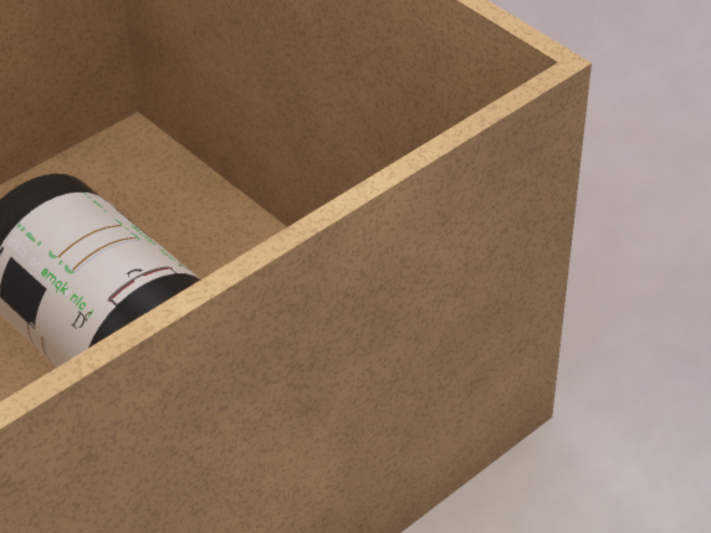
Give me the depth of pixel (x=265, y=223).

0.708 m

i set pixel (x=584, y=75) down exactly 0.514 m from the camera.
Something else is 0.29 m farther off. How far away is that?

0.804 m

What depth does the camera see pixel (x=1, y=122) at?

0.708 m

